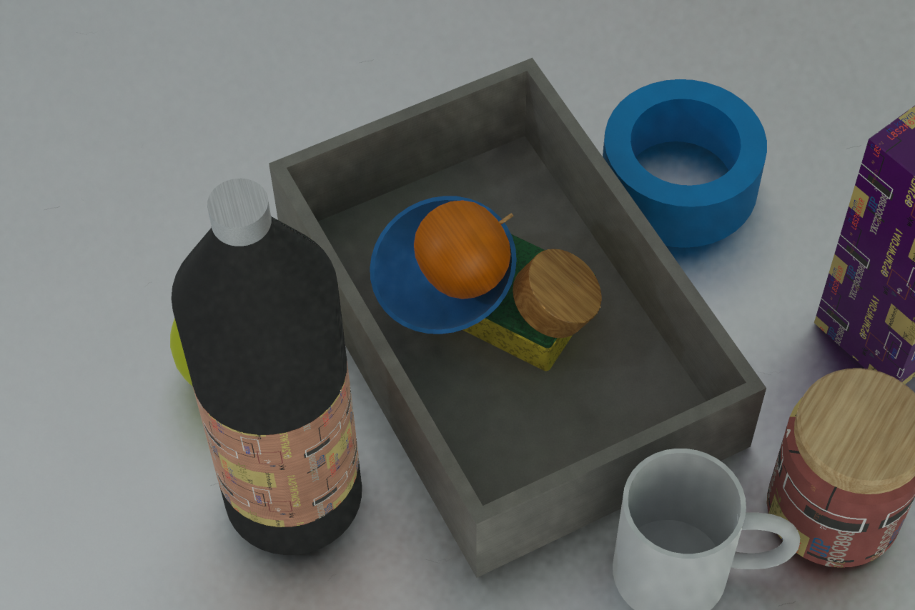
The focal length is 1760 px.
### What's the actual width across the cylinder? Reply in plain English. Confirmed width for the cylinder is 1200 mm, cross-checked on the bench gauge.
About 53 mm, going by the photo. Is 1200 mm a typo?

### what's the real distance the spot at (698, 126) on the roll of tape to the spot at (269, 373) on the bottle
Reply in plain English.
About 464 mm apart.

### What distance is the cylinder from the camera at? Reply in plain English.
The depth is 1121 mm.

